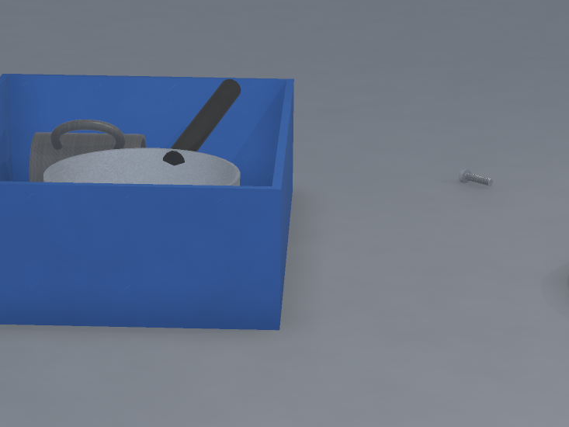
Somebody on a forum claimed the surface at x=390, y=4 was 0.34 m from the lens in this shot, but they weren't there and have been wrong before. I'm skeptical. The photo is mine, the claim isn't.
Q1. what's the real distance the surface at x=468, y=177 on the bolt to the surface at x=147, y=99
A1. It's about 0.35 m.

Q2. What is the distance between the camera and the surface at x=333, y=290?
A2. About 1.44 m from the camera.

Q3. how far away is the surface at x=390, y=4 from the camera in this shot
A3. Roughly 2.8 m from the viewpoint.

